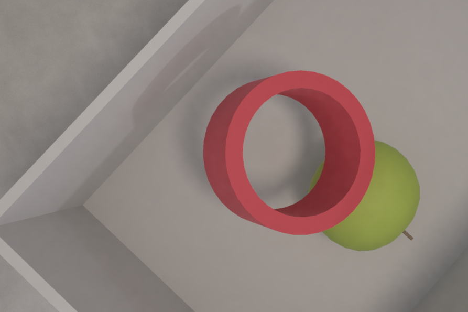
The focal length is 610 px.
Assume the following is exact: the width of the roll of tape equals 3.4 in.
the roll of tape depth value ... 12.8 in
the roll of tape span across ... 3.4 in
